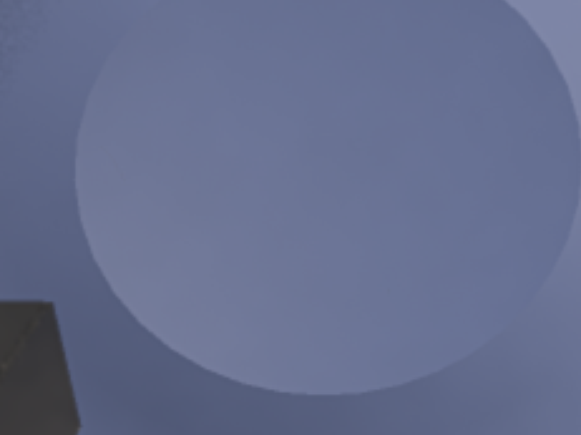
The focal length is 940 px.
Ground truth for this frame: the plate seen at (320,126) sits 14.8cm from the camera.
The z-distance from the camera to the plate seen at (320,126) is 14.8cm.
